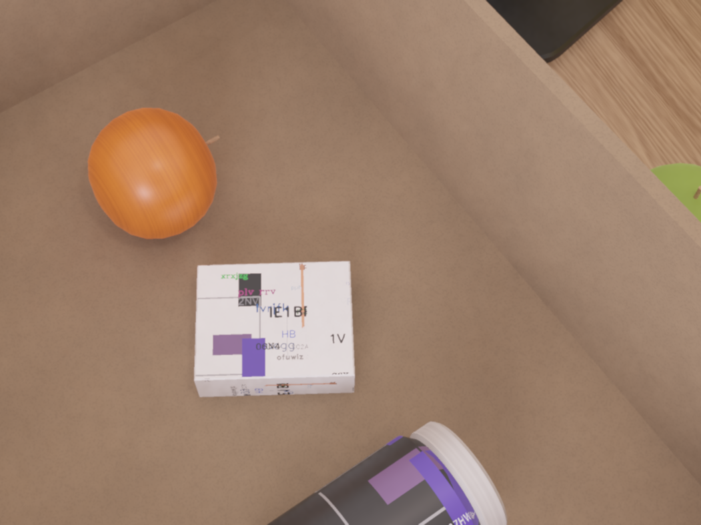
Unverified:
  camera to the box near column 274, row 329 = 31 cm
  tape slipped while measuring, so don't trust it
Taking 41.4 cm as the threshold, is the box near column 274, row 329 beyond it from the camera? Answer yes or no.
Yes
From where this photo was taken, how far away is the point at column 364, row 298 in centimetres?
64.4 cm
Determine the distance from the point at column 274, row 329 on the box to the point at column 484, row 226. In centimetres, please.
14.9 cm
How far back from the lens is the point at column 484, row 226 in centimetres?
65.9 cm
